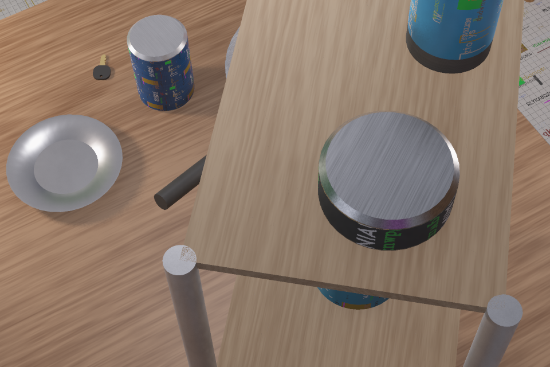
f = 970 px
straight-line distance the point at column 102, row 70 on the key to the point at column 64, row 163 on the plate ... 0.151 m
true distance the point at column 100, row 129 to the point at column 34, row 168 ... 0.095 m
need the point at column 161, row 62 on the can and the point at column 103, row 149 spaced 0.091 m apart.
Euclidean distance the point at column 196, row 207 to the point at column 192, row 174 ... 0.524 m
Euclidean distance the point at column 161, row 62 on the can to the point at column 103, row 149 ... 0.138 m
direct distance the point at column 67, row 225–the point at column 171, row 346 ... 0.206 m
